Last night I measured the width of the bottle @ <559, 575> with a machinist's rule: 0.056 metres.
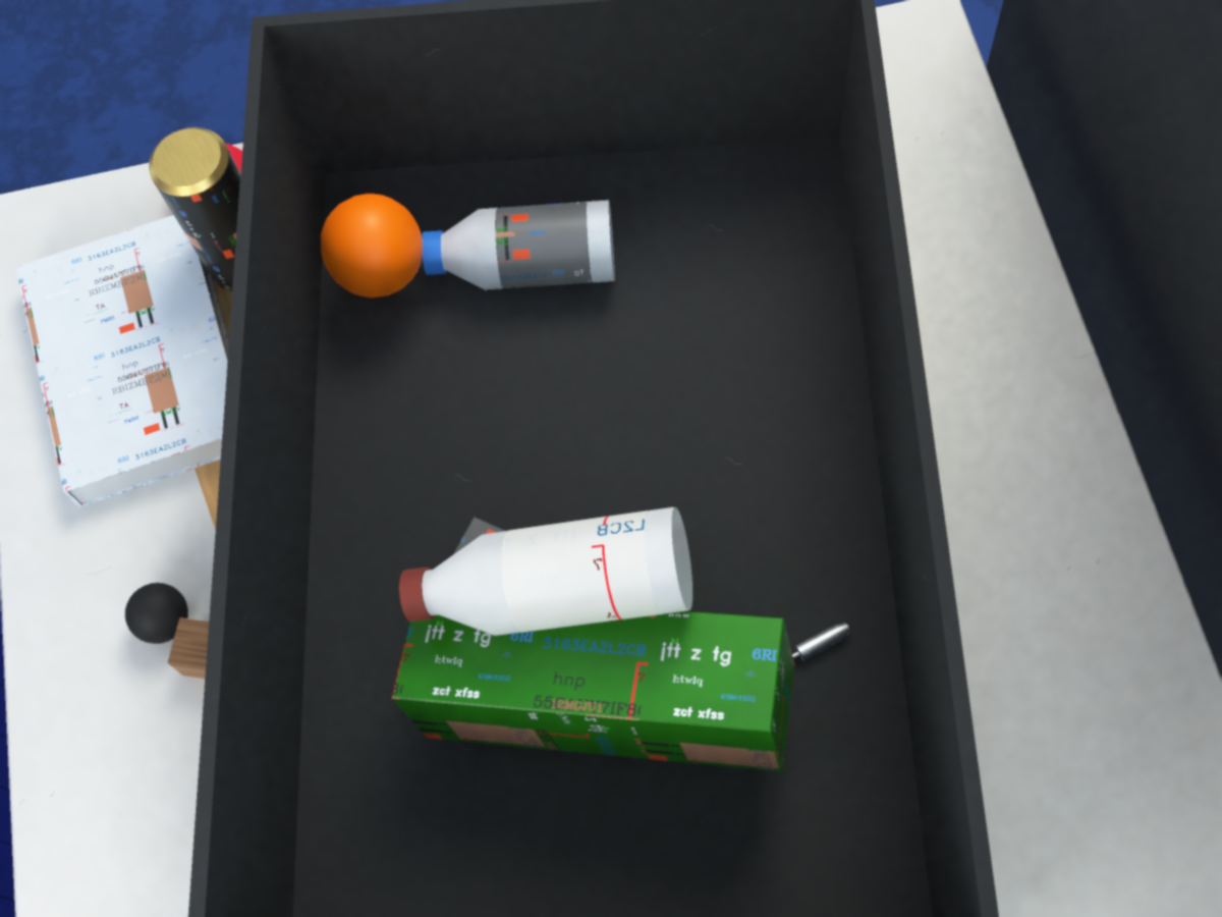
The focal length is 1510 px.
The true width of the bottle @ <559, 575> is 0.056 metres.
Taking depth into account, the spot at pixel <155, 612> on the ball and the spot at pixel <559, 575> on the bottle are 0.296 metres apart.
